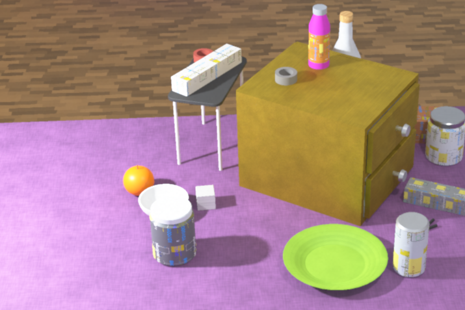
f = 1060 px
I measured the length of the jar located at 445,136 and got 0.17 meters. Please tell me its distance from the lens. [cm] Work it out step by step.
Real size = 17.0 cm (given)
Edge pixels: (442, 165), (448, 106)
Size in pixels = sqrt((448 - 442)^2 + (165 - 106)^2) = 59 px
Distance = focal length * real size / size in pixels = 1060 * 17.0 / 59 = 305.4 cm
